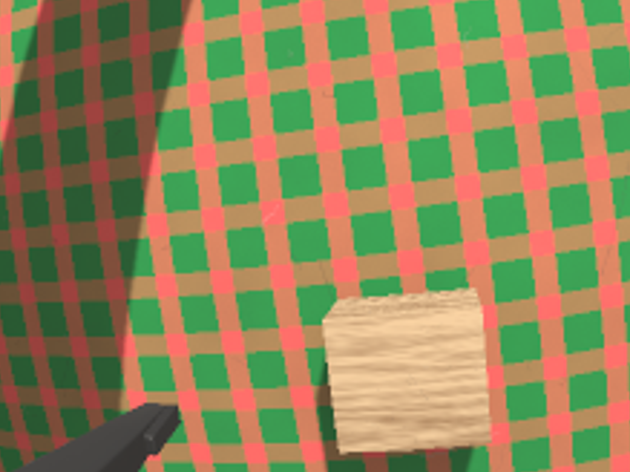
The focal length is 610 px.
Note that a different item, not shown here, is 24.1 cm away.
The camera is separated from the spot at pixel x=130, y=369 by 25.8 cm.
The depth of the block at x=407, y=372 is 19.9 cm.
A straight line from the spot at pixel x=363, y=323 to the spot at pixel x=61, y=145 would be 15.5 cm long.
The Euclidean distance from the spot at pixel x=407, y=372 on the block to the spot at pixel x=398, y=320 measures 1.8 cm.
